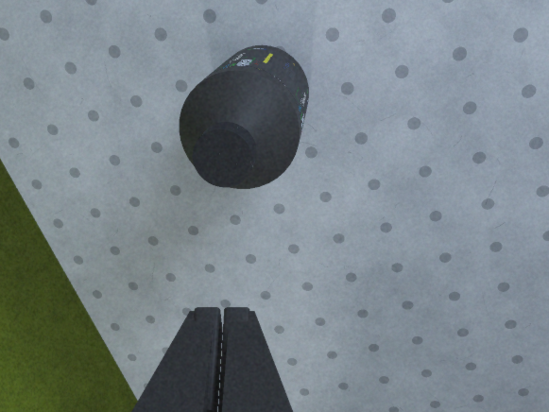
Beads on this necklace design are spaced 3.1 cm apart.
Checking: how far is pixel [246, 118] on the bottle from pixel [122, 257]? I get 24.7 cm.
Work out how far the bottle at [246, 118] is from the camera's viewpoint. 25.4 cm from the camera.
